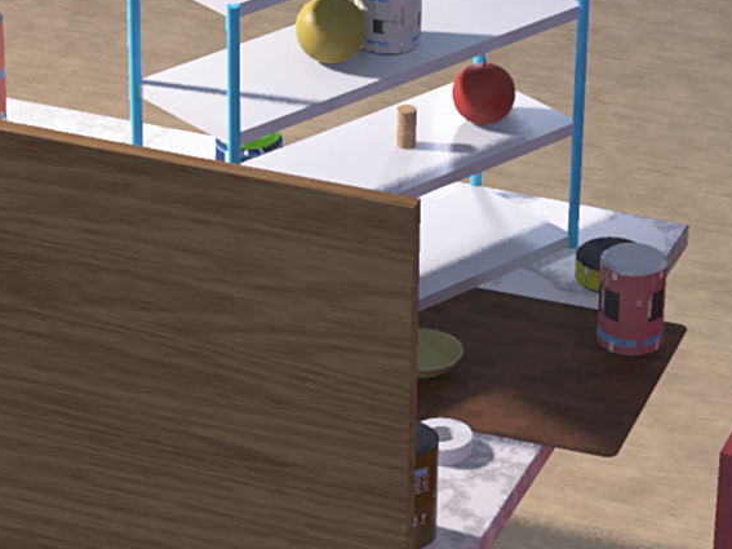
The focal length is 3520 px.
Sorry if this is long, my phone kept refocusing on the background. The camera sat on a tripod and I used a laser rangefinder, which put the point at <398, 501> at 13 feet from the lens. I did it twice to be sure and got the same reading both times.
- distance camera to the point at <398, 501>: 13 feet.
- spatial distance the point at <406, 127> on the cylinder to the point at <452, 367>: 1.1 feet.
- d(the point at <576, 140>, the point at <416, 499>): 2.7 feet.
